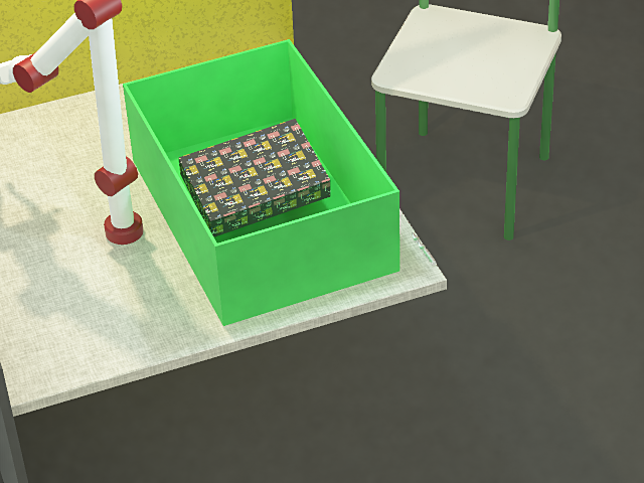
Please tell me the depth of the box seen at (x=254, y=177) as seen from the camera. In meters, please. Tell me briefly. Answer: The distance between the lens and the box seen at (x=254, y=177) is 3.66m.
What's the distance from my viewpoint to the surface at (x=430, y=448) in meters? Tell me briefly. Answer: The surface at (x=430, y=448) is at a depth of 4.23m.
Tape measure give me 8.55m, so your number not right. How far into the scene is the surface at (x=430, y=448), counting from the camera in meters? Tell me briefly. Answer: In camera coordinates, the surface at (x=430, y=448) has a depth of 8.55m.
